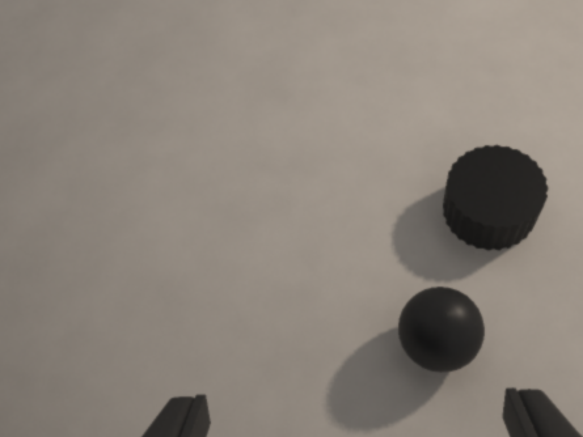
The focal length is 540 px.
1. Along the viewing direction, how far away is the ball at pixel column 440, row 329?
approximately 24.3 centimetres
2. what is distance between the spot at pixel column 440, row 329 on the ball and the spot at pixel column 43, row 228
approximately 26.3 centimetres
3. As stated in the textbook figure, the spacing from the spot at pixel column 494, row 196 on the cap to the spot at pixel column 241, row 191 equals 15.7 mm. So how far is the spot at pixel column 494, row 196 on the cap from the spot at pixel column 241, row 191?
That 15.7 mm doesn't fit this picture. I'd estimate 15.7 centimetres.
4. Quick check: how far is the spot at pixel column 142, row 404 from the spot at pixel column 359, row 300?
approximately 13.1 centimetres
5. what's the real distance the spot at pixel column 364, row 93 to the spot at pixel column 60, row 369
approximately 25.9 centimetres
